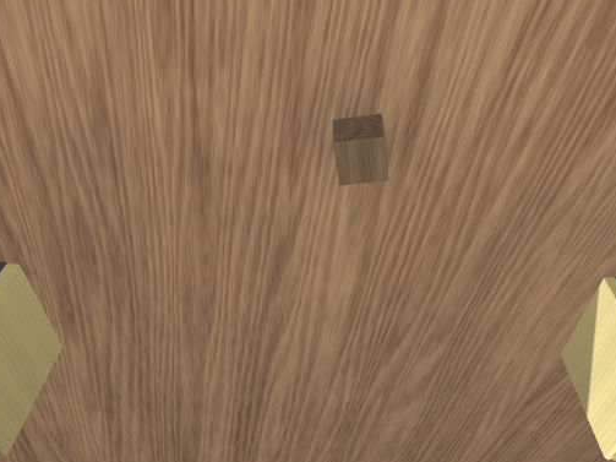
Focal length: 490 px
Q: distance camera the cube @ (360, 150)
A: The camera is 20.1 cm from the cube @ (360, 150).
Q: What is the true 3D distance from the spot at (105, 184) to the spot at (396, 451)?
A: Approximately 32.2 cm.
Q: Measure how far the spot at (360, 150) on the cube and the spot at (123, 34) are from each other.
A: Close to 10.5 cm.
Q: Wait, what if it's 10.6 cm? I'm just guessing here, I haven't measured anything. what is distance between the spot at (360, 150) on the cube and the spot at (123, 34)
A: 10.5 cm or so.
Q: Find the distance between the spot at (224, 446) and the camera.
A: 41.4 cm from the camera.
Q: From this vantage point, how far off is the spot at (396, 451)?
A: It's about 41.3 cm away.
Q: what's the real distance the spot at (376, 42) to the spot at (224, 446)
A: I get 35.1 cm.
